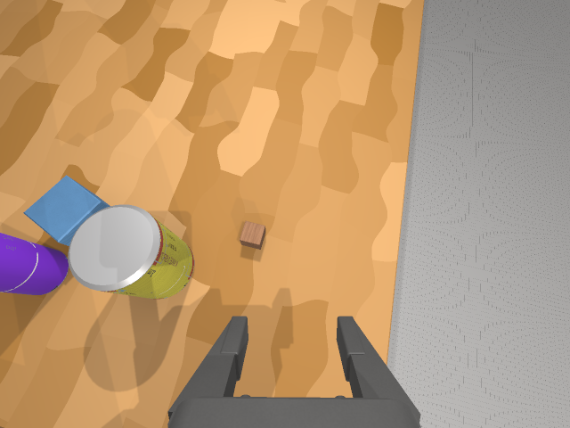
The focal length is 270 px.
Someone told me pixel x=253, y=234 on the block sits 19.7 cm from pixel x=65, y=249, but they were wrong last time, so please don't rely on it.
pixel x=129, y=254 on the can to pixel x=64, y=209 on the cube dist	13.4 cm
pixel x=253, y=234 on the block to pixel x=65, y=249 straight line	23.2 cm
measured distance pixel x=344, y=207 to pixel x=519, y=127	145.2 cm
